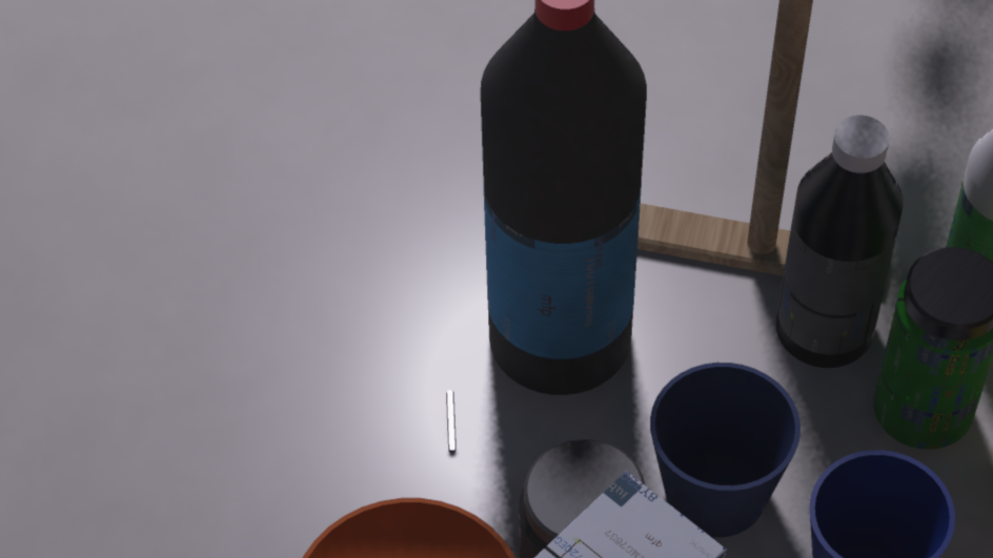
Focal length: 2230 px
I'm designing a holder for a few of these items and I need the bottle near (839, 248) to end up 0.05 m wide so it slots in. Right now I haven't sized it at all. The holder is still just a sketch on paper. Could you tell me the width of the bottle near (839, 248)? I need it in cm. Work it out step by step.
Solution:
Depth ≈ 127.1 cm
Edges: (791, 232), (893, 250)
Apparent span = √((893 - 791)² + (250 - 232)²) = 104 px
Actual span = depth · apparent span / focal length = 127.1 · 104 / 2230 = 5.9 cm
